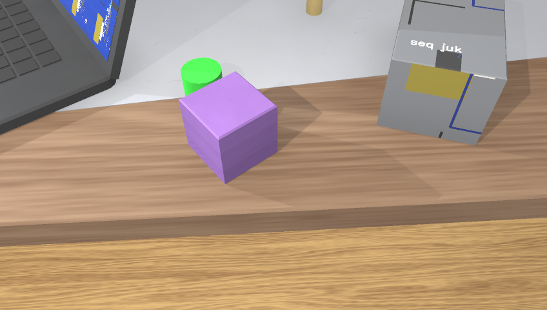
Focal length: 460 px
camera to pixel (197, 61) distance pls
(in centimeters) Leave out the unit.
37.2
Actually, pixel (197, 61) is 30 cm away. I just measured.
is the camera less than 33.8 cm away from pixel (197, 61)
yep
